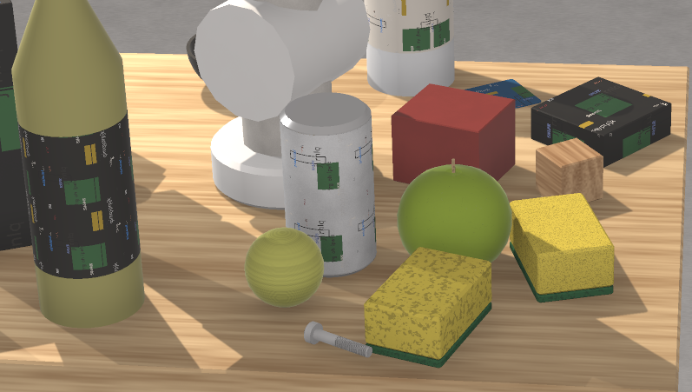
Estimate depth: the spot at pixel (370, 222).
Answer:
1.61 m.
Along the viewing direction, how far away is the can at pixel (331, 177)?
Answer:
1.57 m.
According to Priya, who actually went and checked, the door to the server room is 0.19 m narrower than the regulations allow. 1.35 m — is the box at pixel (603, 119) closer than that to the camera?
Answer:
No.
